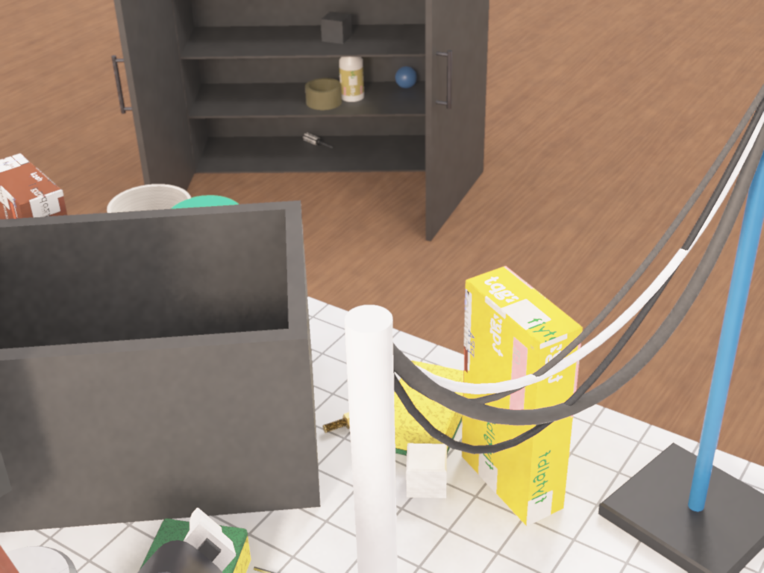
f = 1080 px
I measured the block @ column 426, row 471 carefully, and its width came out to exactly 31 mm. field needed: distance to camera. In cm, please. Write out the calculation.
Physical size = 3.1 cm, as given
Opposite edges: (406, 471), (445, 471)
Size in the image = 445 - 406 = 39 px
Distance from the camera = focal length × physical size / size in the image = 1080 × 3.1 / 39 = 85.8 cm
